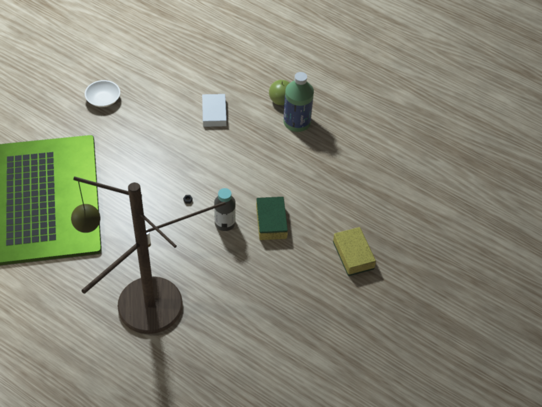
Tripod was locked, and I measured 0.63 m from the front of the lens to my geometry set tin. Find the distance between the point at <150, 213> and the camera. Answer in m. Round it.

approx. 2.2 m

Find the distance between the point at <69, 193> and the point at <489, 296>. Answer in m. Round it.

approx. 1 m

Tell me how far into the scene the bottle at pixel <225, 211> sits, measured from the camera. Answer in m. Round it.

approx. 2.1 m

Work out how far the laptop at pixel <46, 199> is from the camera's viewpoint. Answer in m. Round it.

approx. 2.2 m

